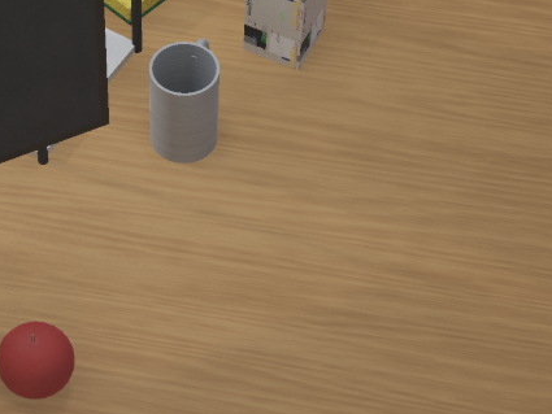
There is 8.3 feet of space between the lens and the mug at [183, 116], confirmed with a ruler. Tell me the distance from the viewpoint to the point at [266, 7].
The camera is 8.7 feet from the point at [266, 7].

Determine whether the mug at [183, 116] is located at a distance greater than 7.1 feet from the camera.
yes

